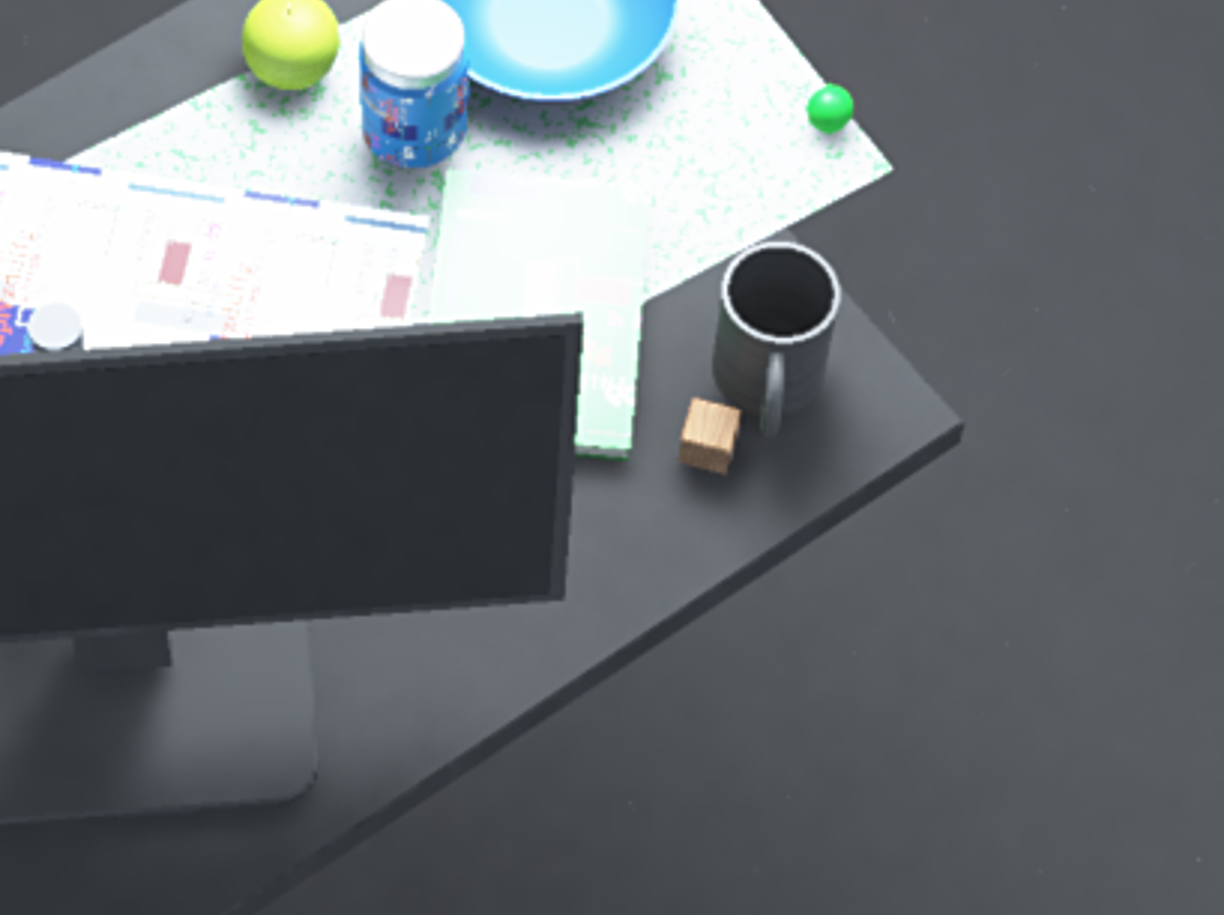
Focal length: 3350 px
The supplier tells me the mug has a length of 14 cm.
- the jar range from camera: 268 cm.
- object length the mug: 14 cm.
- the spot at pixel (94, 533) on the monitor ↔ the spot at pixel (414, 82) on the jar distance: 54 cm.
